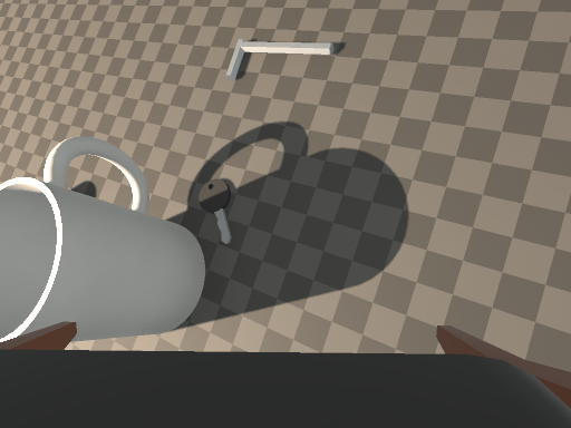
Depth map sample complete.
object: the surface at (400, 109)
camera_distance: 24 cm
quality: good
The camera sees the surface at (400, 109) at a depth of 24 cm.
